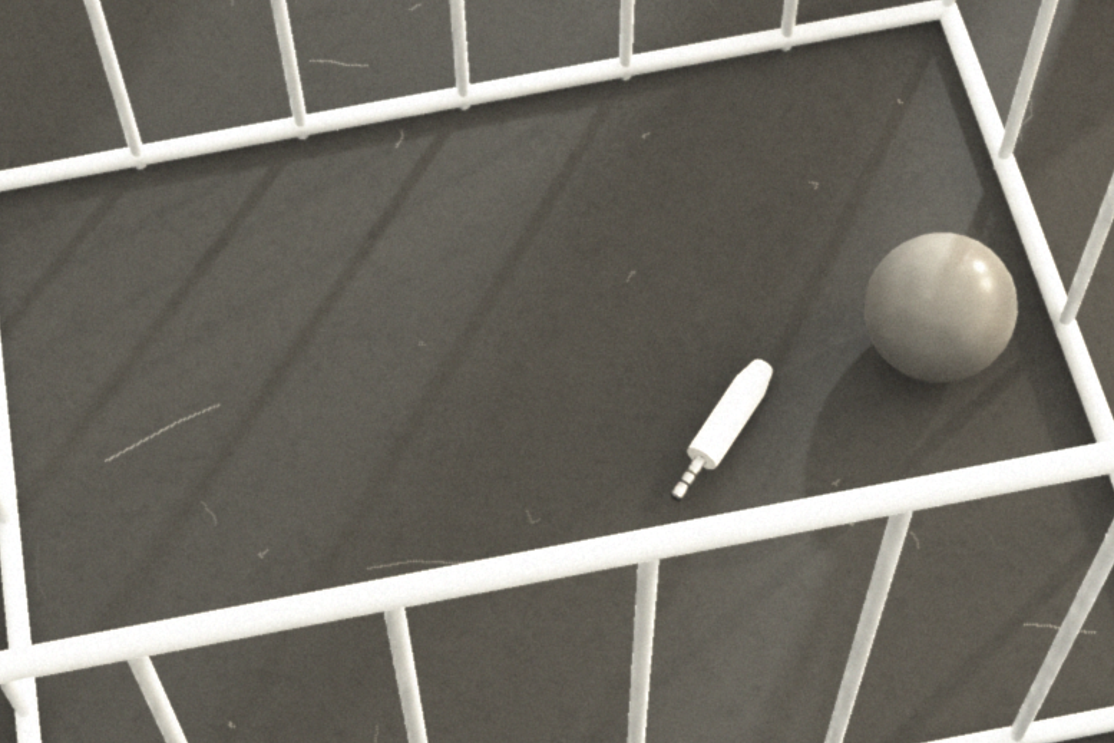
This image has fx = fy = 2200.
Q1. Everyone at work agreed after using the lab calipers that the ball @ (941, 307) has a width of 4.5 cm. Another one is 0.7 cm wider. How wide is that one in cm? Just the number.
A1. 5.2

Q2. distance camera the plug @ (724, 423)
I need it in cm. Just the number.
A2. 68.5

